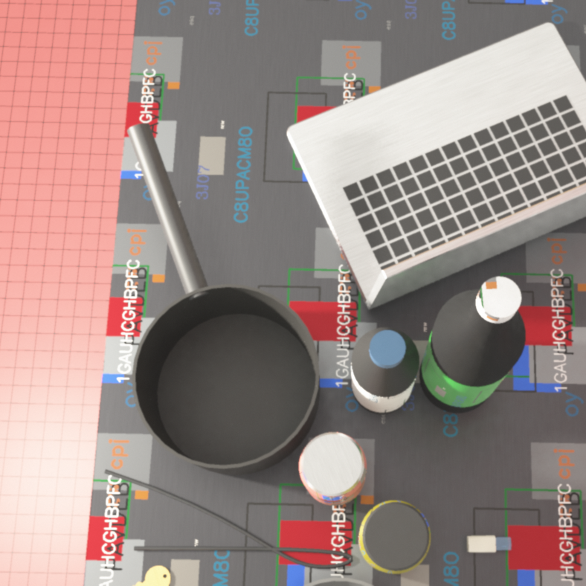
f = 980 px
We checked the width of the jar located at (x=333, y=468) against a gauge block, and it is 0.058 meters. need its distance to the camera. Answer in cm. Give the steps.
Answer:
True size ≈ 5.8 cm, as given
Edges: (304, 483), (363, 453)
Apparent size = √((363 − 304)² + (483 − 453)²) = 66 px
Depth = focal length × true size / apparent size = 980 × 5.8 / 66 = 86.1 cm
